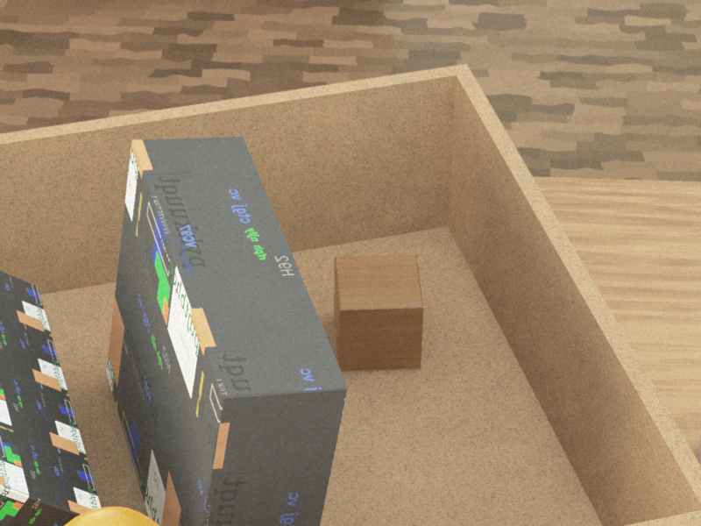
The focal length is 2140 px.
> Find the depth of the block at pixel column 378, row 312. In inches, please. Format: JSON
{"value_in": 48.9}
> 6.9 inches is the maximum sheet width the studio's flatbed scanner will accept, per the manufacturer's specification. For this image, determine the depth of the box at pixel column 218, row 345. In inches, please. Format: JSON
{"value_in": 40.5}
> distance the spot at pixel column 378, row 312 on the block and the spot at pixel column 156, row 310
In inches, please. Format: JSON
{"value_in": 6.7}
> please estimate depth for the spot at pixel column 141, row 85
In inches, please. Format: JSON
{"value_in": 116.4}
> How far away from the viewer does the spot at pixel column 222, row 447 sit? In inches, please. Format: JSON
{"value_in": 40.1}
